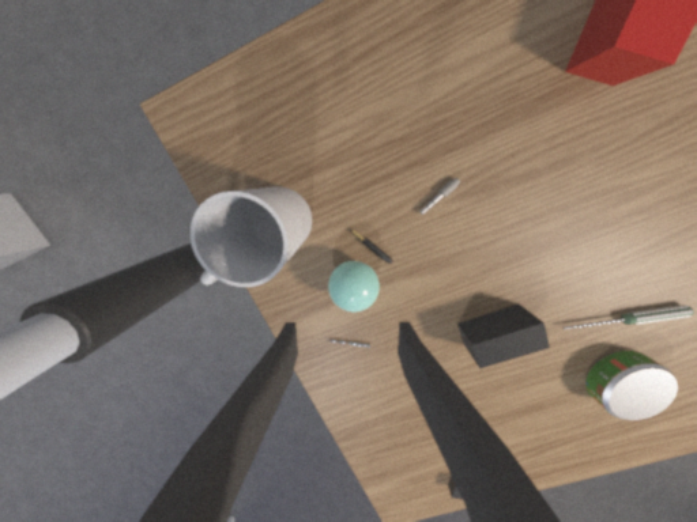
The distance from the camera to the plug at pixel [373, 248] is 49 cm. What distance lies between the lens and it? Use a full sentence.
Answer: Along the camera's viewing axis, the plug at pixel [373, 248] is 49 cm out.
